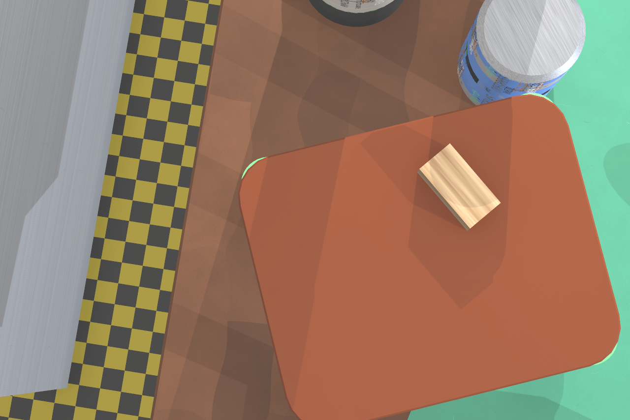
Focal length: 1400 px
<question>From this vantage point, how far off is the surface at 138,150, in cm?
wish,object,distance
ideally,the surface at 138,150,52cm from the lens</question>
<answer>176</answer>
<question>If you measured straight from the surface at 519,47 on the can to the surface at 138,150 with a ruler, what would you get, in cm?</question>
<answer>99</answer>
